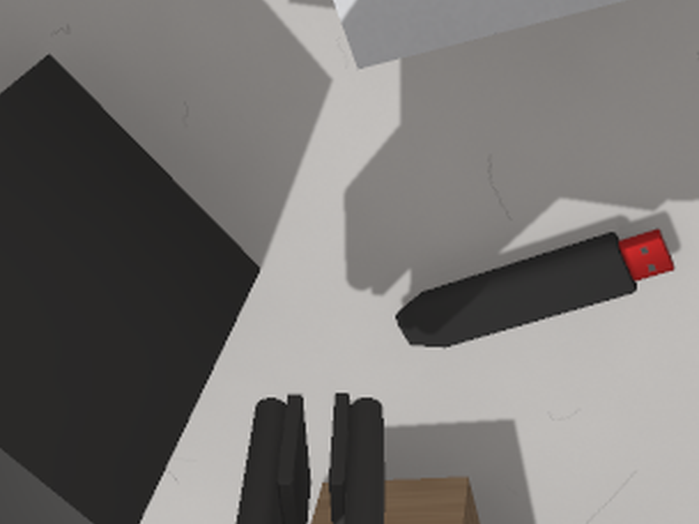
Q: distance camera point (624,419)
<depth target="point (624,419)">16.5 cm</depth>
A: 16.5 cm.
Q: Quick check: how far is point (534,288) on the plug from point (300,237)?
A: ~4 cm.
